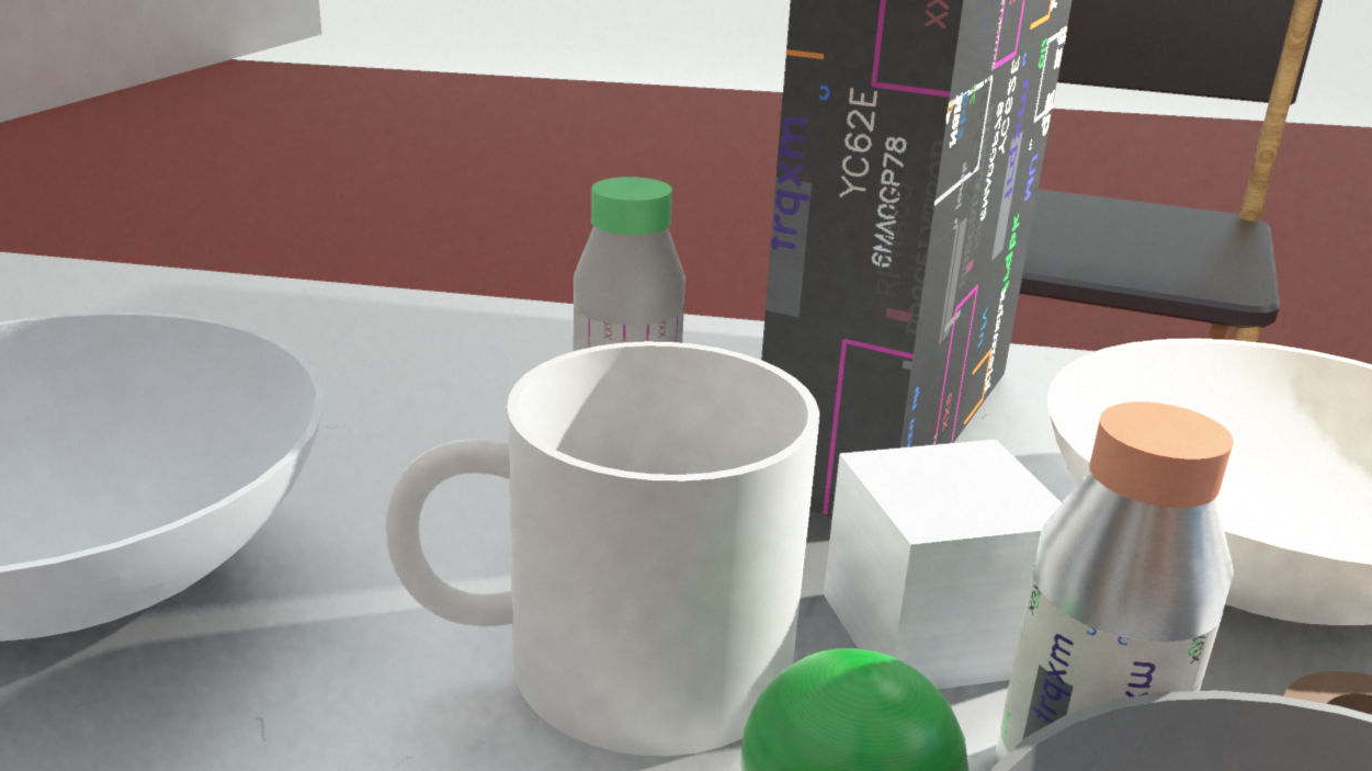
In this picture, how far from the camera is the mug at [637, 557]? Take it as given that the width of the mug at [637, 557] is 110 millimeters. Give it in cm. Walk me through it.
Physical size = 11.0 cm (from the question)
Edge pixels: (386, 519), (803, 564)
Apparent size = sqrt((803 - 386)**2 + (564 - 519)**2) = 419 px
Focal length ~ 1250 px
Distance = focal length * physical size / apparent size = 1250 * 11.0 / 419 = 32.8 cm
